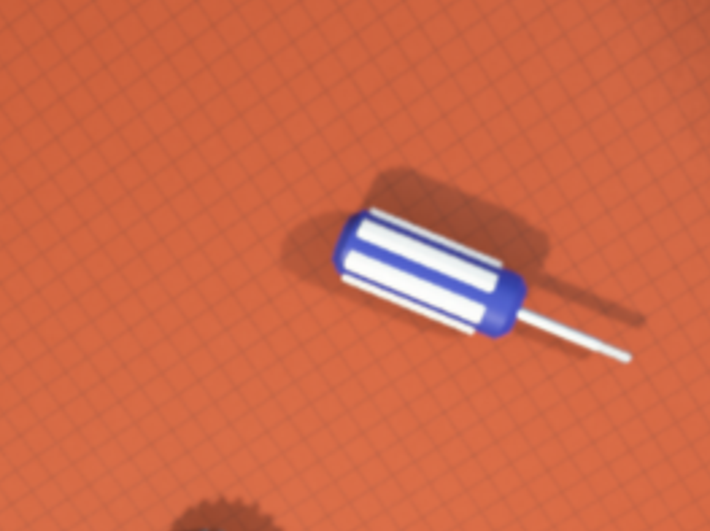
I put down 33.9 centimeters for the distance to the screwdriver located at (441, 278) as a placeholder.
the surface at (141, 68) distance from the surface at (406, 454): 14.4 centimeters
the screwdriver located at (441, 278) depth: 26.5 centimeters
